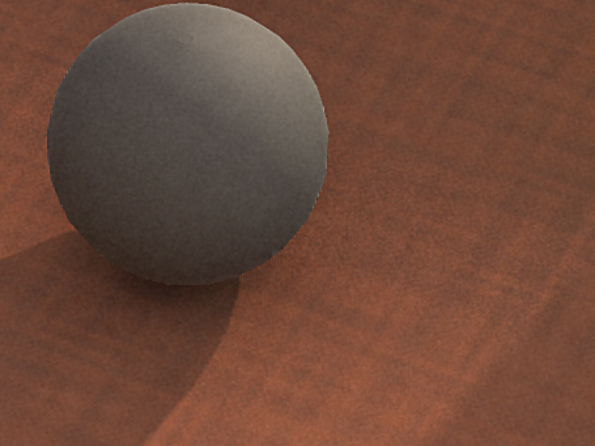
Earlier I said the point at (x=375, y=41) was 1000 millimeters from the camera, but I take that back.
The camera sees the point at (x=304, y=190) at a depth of 1011 millimeters.
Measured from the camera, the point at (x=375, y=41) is 1103 millimeters away.
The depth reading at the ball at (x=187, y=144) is 993 millimeters.
